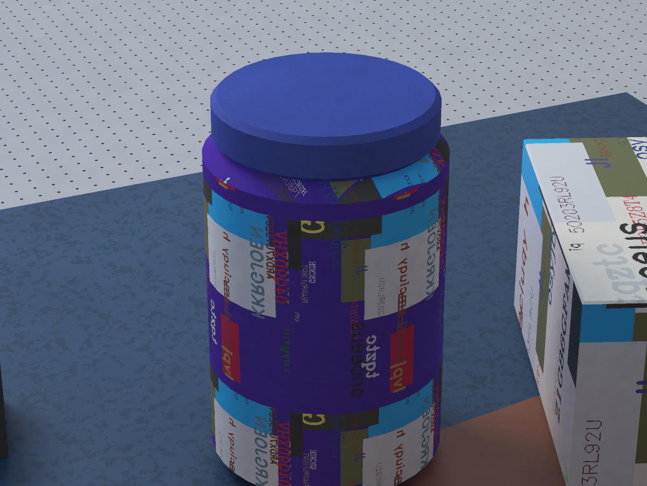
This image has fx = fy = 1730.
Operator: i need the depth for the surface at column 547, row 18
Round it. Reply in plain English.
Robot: It's 333 cm away.
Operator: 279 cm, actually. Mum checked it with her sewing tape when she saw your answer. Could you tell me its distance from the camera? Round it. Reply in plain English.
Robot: That's 279 cm.
